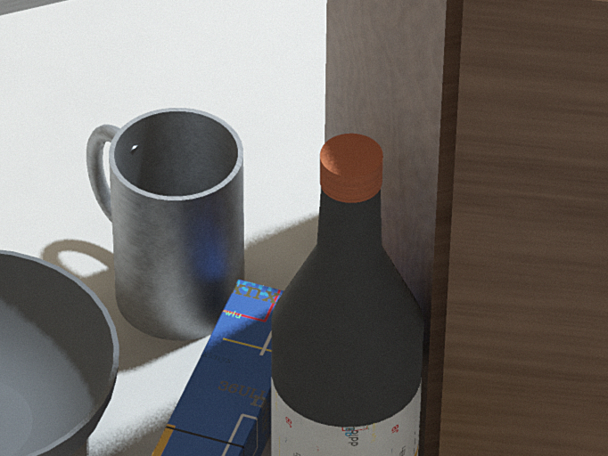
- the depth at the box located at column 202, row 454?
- 5.8 feet
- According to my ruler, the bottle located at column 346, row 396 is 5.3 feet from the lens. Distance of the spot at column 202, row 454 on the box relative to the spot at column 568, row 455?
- 0.7 feet
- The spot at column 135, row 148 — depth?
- 6.1 feet
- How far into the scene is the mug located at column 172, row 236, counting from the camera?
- 6 feet
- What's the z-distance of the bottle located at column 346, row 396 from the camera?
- 5.3 feet
